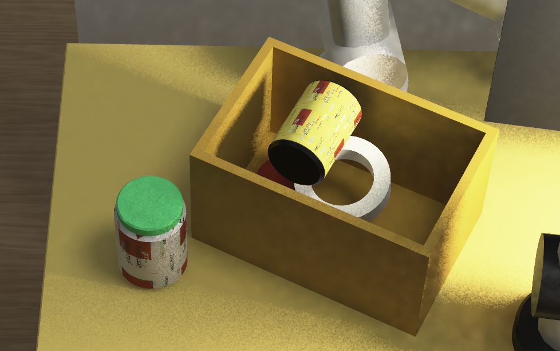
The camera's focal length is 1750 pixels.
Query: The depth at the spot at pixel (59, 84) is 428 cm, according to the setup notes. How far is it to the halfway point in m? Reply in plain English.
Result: It works out to 2.14 m.
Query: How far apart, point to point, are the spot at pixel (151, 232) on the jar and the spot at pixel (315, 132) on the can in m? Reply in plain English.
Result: The vector from the spot at pixel (151, 232) on the jar to the spot at pixel (315, 132) on the can has a length of 0.28 m.
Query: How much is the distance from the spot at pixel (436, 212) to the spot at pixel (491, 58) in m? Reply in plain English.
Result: The segment joining the spot at pixel (436, 212) and the spot at pixel (491, 58) has a length of 0.34 m.
